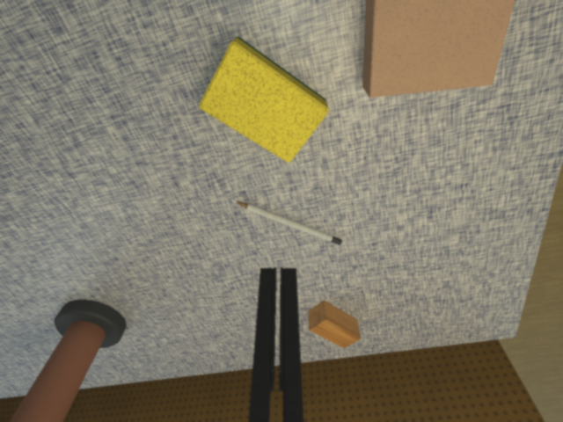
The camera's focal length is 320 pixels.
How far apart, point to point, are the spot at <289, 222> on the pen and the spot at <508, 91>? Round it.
It comes to 22cm.
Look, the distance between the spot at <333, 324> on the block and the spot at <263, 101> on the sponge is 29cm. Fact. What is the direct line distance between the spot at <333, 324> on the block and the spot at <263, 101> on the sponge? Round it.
You said it's 29cm.
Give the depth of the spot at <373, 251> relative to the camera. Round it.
The depth is 37cm.
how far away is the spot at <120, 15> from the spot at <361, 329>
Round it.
I get 45cm.
